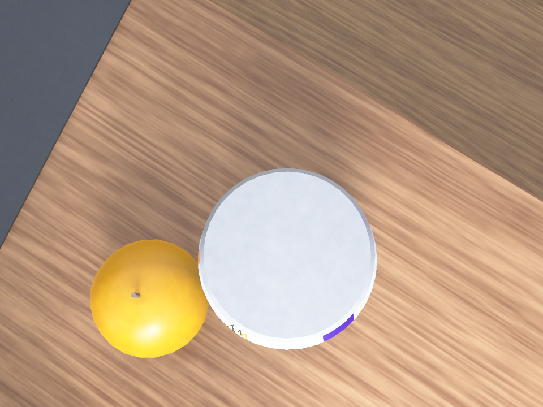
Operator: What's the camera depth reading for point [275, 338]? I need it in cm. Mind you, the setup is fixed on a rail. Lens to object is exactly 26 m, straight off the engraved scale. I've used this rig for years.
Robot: It looks closer to 26 cm, so I'd double-check that 26 m.
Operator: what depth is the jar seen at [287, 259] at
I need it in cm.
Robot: About 26 cm from the camera.
